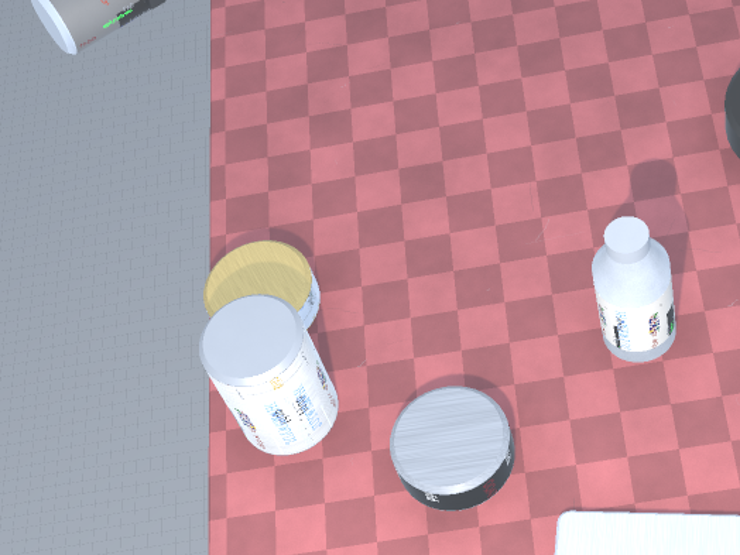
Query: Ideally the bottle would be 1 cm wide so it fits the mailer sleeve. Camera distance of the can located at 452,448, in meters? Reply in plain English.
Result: Seen from the camera, the can located at 452,448 lies at a depth of 1.063 metres.
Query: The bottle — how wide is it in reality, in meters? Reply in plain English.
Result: The width of the bottle is 0.051 metres.
